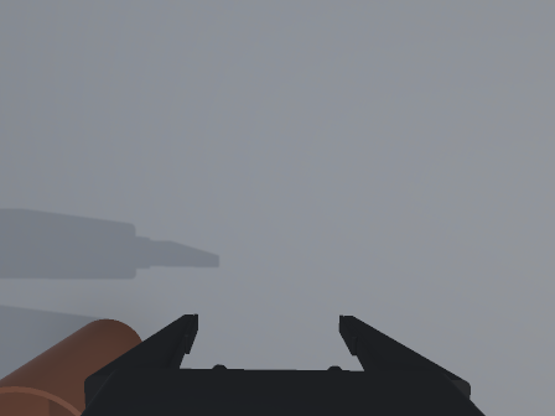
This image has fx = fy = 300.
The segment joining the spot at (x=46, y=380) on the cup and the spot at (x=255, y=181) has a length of 6.5 in.
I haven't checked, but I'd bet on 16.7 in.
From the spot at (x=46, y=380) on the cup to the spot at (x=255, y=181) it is 6.5 in.
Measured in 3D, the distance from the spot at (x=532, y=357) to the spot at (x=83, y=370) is 12.5 in.
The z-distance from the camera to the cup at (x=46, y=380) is 5.6 in.
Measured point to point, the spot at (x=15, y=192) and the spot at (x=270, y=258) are 7.6 in apart.
